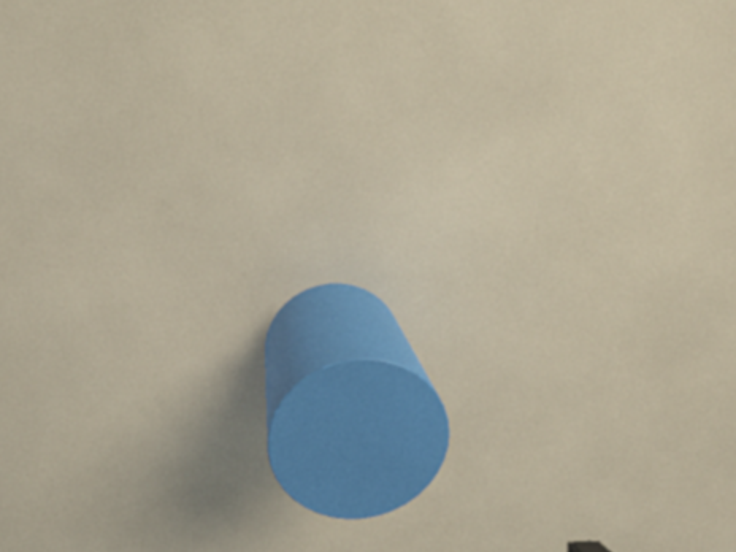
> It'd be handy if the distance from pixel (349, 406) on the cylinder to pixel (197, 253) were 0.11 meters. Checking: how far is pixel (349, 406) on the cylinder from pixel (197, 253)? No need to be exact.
approx. 0.09 meters
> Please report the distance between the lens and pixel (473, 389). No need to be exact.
approx. 0.27 meters
